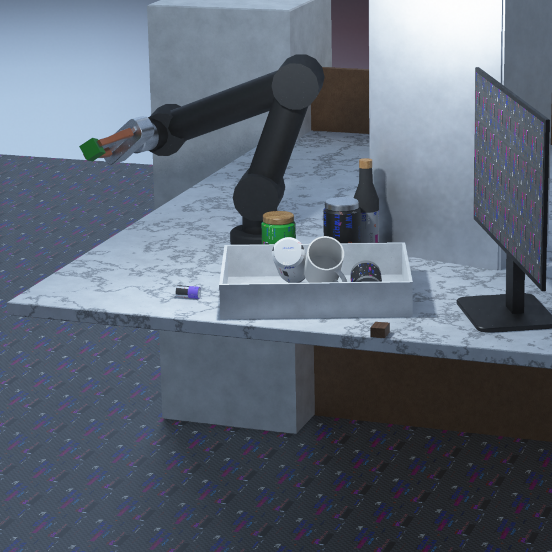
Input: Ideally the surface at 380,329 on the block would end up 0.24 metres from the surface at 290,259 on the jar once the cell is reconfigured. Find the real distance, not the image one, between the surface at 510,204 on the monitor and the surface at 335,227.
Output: 0.52 metres
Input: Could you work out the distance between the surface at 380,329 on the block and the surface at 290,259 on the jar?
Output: 0.3 metres
